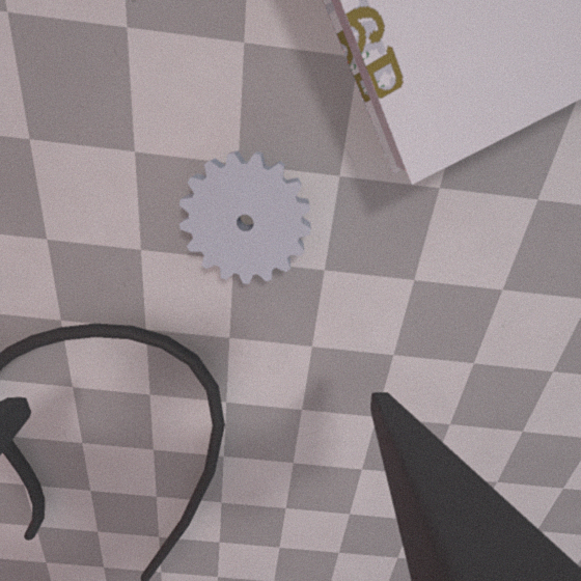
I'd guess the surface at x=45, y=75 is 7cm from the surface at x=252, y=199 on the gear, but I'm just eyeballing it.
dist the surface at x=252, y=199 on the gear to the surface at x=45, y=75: 8cm.
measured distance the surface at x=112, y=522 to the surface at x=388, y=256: 21cm.
